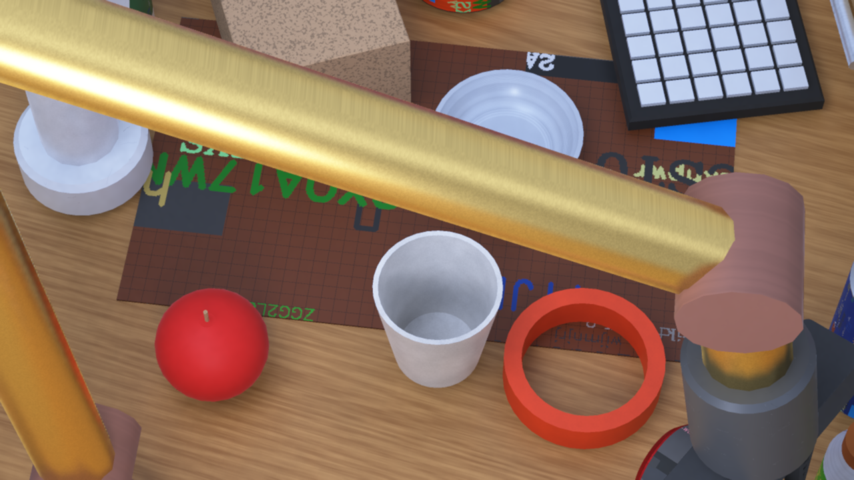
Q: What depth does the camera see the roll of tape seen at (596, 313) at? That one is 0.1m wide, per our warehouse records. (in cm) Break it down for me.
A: Physical span ~ 10.0 cm (given)
Endpoints: (504, 362), (663, 375)
Span in pixels = sqrt((663 - 504)**2 + (375 - 362)**2) = 160 px
Focal length ~ 2030 px
Distance = focal length * physical span / span in pixels = 2030 * 10.0 / 160 = 126.9 cm
